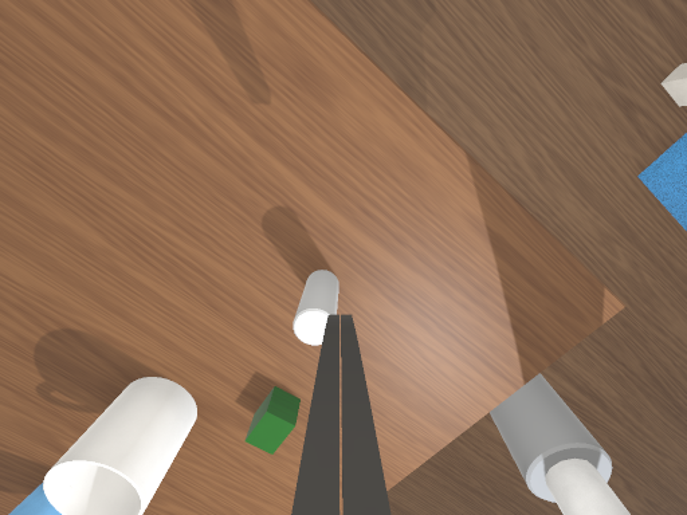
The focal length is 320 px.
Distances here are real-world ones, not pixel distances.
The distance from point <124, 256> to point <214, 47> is 19.5 cm.
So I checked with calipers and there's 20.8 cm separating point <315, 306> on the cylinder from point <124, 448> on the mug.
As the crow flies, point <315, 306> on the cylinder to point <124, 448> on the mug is 20.8 cm.
